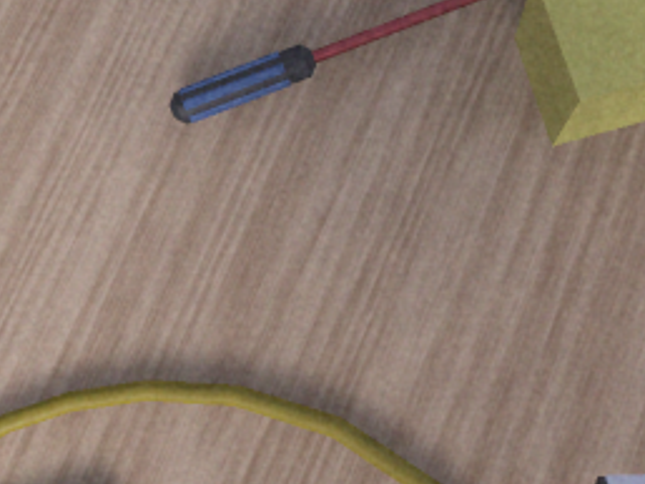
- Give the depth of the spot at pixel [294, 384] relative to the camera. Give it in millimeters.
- 211 mm.
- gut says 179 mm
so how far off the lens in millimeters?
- 211 mm.
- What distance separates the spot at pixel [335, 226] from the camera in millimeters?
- 218 mm.
